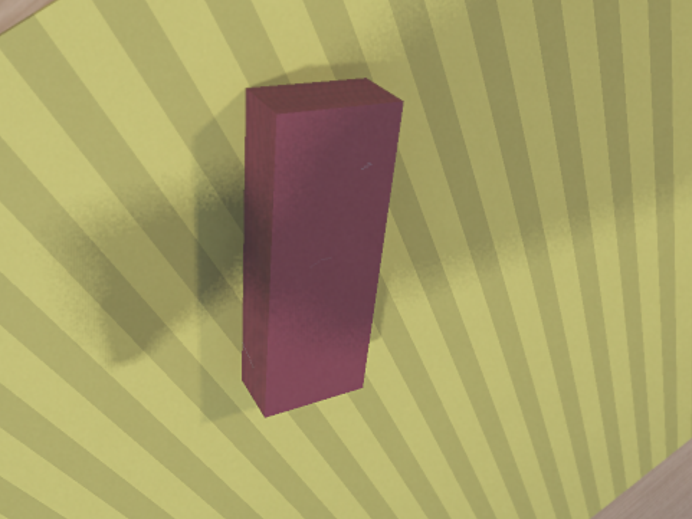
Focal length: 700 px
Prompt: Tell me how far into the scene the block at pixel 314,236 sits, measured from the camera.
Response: 0.139 m

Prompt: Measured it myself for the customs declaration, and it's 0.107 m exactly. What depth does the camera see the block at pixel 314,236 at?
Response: 0.107 m

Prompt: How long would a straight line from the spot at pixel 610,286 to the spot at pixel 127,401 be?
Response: 0.121 m

